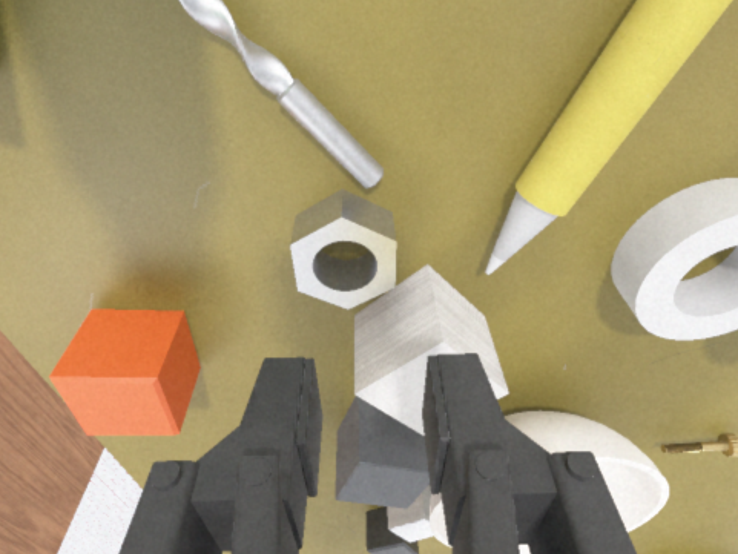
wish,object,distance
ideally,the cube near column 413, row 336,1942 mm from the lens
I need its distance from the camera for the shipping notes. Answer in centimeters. Depth: 14.7 centimeters.
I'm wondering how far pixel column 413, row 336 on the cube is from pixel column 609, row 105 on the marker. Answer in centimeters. About 8.4 centimeters, straight-line.
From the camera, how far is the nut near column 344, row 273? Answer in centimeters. The depth is 15.6 centimeters.
